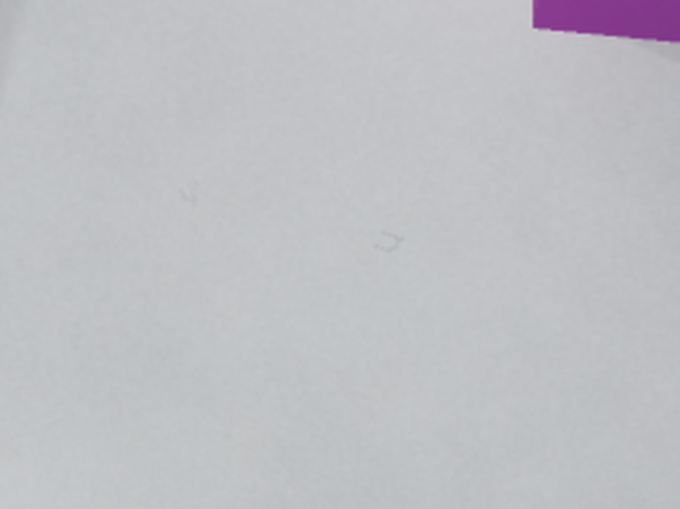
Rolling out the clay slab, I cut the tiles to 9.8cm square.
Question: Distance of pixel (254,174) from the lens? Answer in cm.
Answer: Close to 13.9cm.

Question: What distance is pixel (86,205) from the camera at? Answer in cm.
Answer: That's 14.3cm.

